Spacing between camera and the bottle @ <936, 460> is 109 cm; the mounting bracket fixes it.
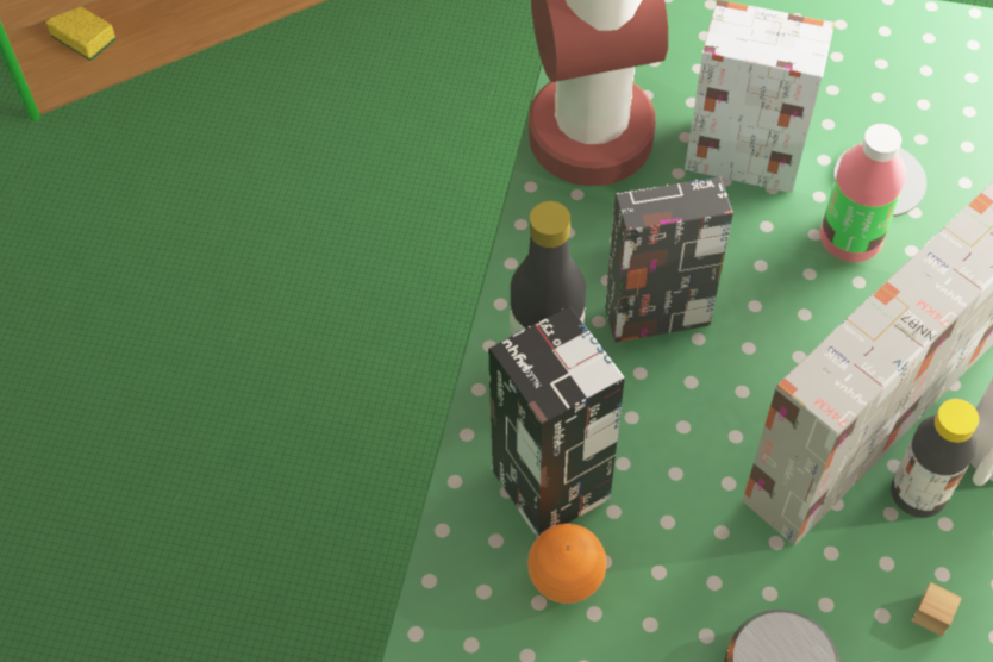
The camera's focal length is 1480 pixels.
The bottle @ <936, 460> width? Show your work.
Distance from the camera = 109.0 cm (your figure)
Opposite edges: (910, 444), (963, 471)
Size in the image = √((963 − 910)² + (471 − 444)²) = 59 px
True size = distance from the camera × size in the image / focal length = 109.0 × 59 / 1480 = 4.3 cm
